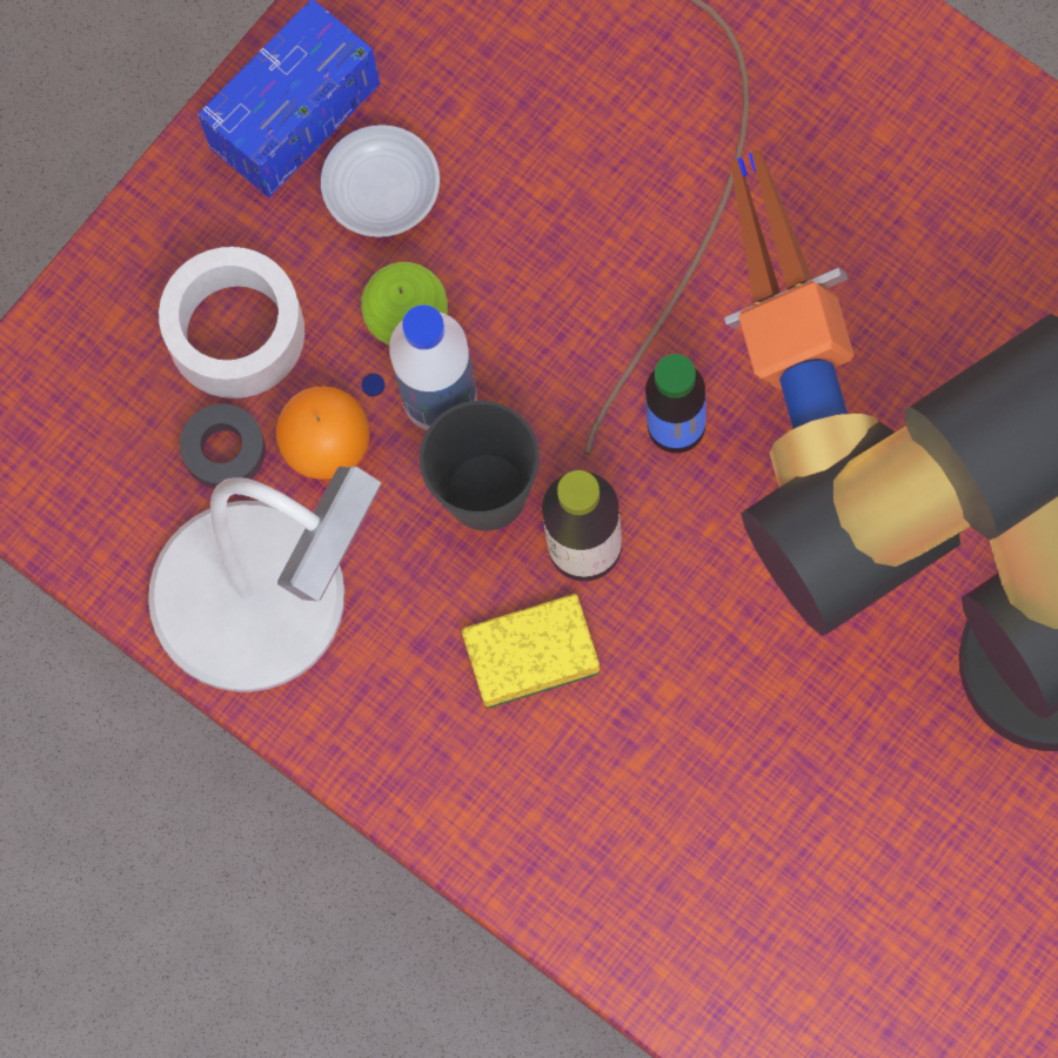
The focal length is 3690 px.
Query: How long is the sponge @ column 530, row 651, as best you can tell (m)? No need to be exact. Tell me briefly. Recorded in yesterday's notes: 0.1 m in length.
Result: It's 0.1 m.
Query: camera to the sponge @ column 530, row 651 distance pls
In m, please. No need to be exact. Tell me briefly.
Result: The depth is 3.1 m.
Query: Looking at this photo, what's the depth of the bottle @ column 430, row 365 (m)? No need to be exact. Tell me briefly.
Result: Depth: 3 m.
